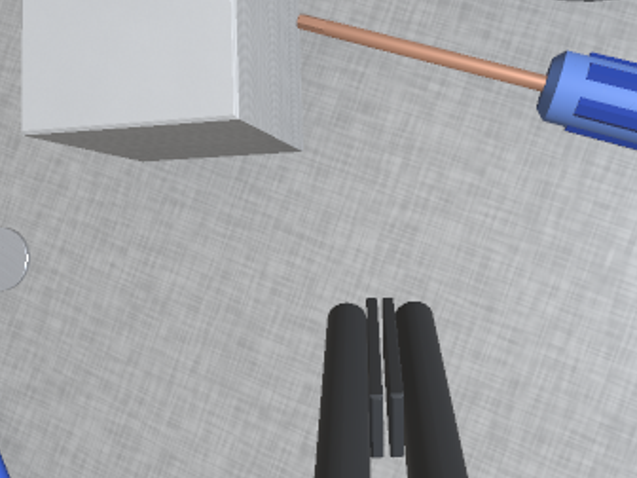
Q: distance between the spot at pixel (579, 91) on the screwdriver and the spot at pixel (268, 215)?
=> The segment joining the spot at pixel (579, 91) on the screwdriver and the spot at pixel (268, 215) has a length of 10.8 cm.
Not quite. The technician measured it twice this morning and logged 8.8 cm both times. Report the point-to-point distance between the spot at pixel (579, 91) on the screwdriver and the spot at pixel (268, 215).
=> The distance from the spot at pixel (579, 91) on the screwdriver to the spot at pixel (268, 215) is 8.8 cm.
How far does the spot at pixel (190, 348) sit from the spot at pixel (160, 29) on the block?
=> The segment joining the spot at pixel (160, 29) on the block and the spot at pixel (190, 348) has a length of 9.1 cm.
